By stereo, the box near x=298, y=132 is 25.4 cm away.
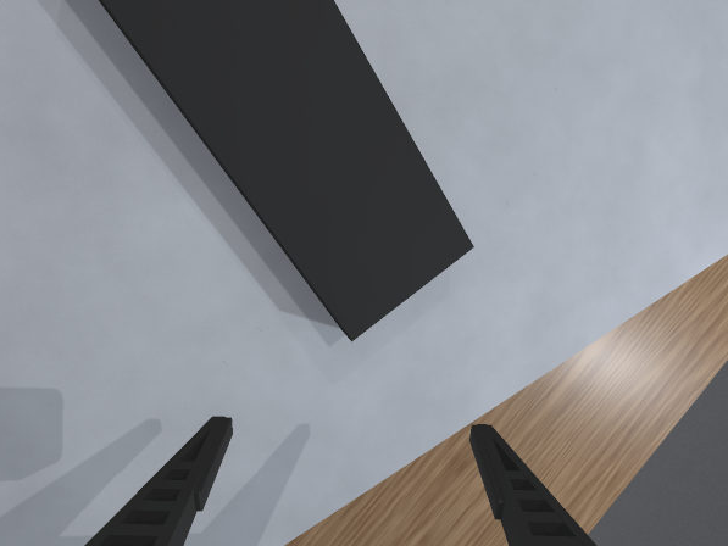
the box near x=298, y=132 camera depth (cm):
25.4
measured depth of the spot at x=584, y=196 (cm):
35.4
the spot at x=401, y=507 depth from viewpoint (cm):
35.8
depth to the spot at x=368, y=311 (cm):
28.7
